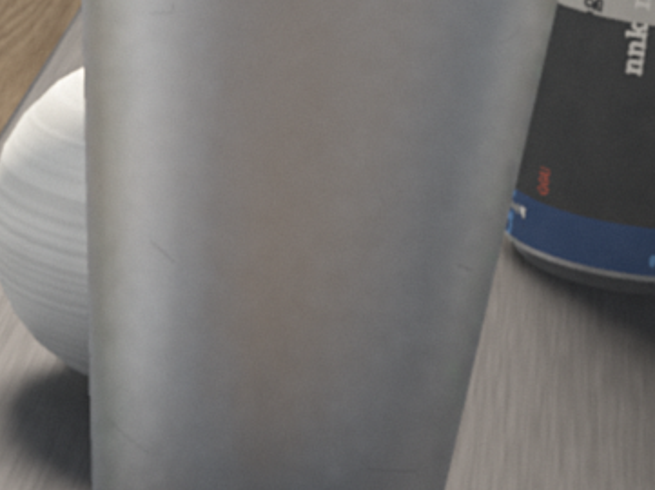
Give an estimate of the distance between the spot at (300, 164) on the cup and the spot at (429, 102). 20 millimetres
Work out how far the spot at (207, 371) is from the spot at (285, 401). 12 millimetres
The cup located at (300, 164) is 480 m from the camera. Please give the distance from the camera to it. I think there's been a mix-up: it looks like 484 millimetres, not 480 m.
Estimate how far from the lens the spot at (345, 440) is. 502 millimetres
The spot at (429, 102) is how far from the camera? 485 millimetres
